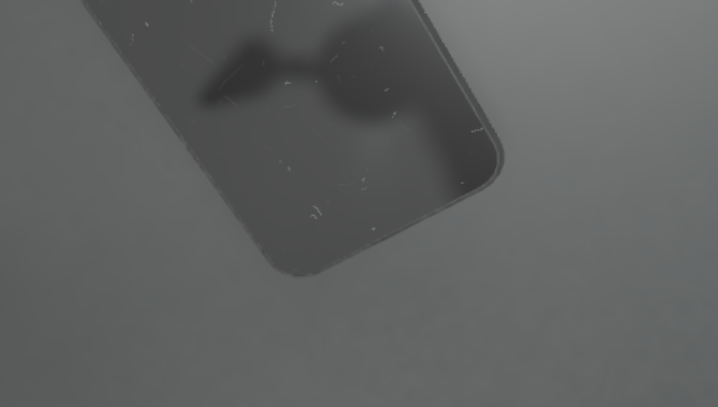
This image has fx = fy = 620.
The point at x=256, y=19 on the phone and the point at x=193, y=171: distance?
The distance is about 5.1 cm.
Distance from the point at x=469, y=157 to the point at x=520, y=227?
About 3 cm.
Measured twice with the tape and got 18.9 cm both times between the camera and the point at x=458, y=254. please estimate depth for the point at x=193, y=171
18.2 cm.
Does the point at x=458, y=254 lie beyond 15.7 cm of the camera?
Yes
